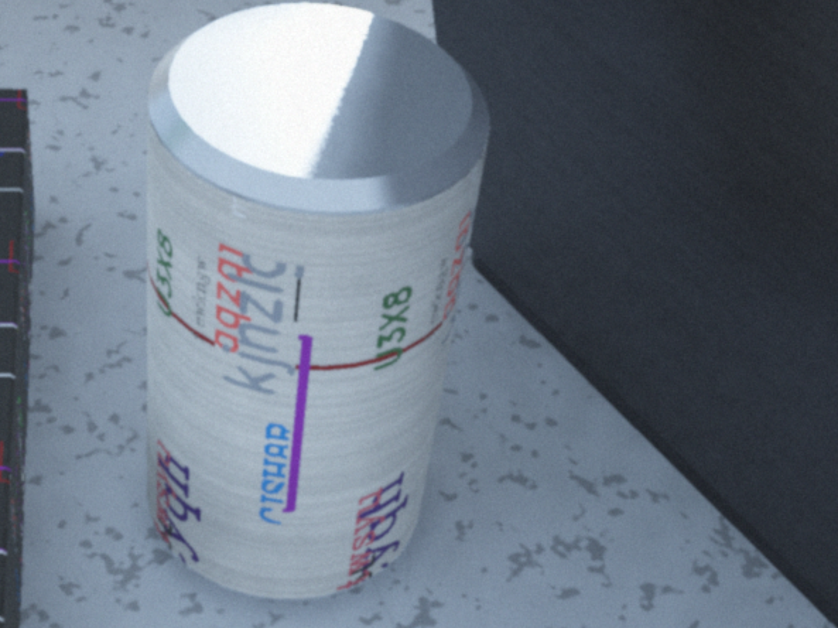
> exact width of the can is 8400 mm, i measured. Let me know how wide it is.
About 63 mm, going by the photo. Is 8400 mm a typo?
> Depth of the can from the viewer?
The depth is 291 mm.
